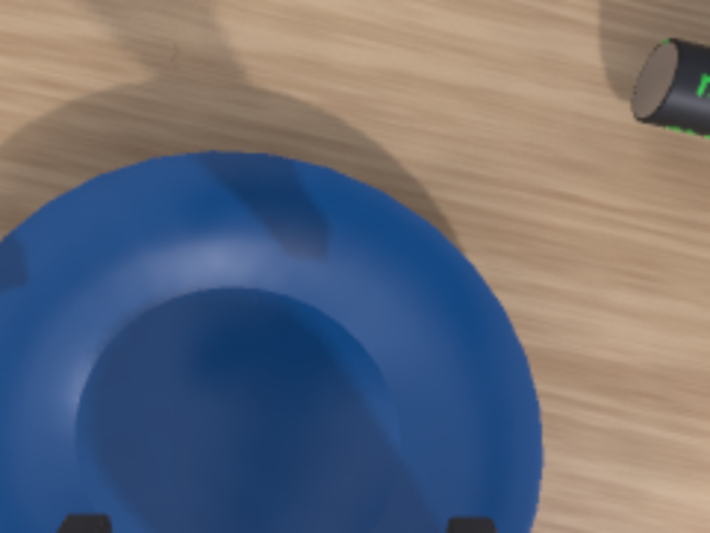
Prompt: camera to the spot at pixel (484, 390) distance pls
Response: ~176 millimetres

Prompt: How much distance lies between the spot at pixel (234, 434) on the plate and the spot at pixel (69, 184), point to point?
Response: ~86 millimetres

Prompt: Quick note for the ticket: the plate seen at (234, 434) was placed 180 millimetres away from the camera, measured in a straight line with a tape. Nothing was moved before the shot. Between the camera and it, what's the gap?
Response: 180 millimetres

